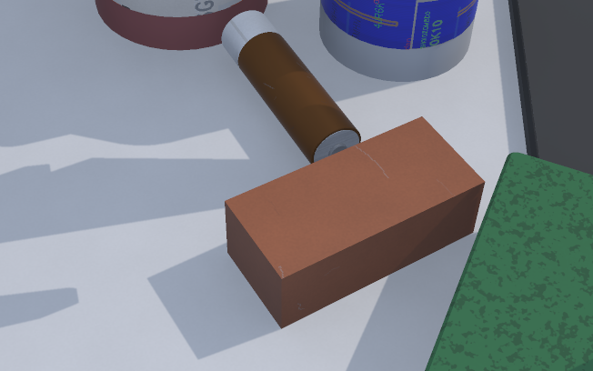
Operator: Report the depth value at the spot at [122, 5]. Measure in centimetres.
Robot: 35 cm
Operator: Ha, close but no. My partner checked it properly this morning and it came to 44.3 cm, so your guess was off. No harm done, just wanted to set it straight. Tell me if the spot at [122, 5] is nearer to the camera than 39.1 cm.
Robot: no
